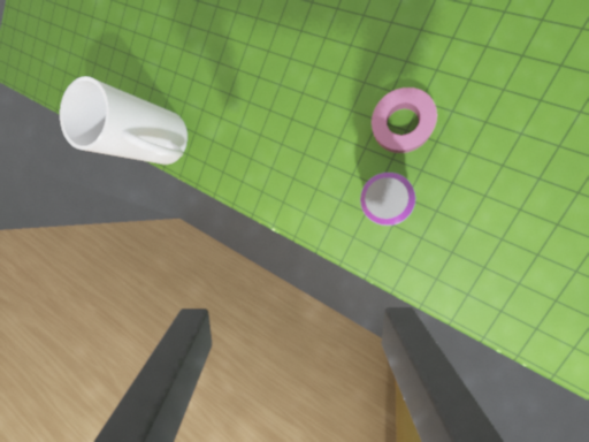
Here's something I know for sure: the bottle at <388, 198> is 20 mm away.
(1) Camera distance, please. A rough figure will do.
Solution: Roughly 20 cm. The 20 mm figure must have the wrong number or unit.
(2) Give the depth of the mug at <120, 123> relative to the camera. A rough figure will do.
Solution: Around 29 cm
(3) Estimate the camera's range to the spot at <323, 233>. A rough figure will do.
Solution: Around 33 cm
